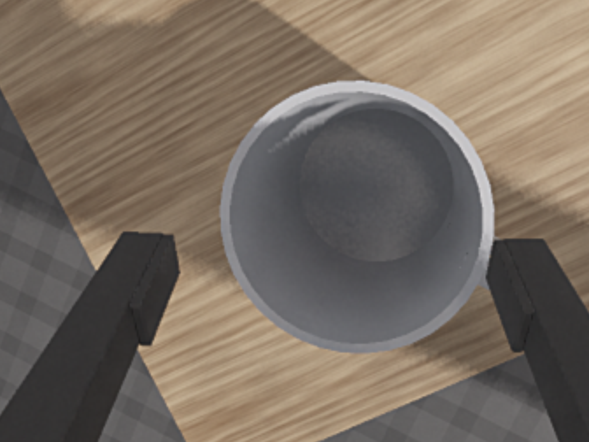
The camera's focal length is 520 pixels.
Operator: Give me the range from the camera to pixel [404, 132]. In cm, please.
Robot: ~24.2 cm
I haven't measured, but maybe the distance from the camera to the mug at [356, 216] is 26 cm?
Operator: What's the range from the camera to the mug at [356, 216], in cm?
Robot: ~25.4 cm
